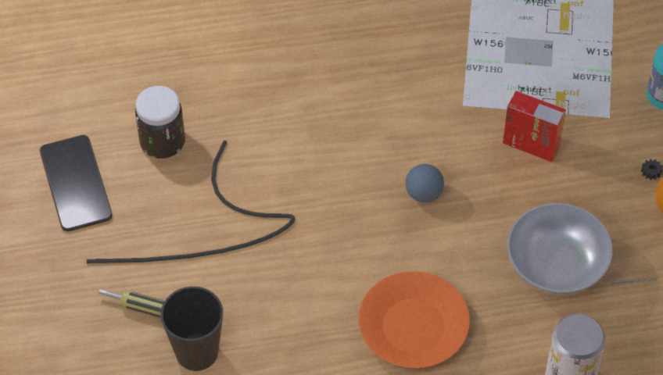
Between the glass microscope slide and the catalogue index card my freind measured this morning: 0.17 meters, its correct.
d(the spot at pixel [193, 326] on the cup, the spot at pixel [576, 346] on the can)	0.51 meters.
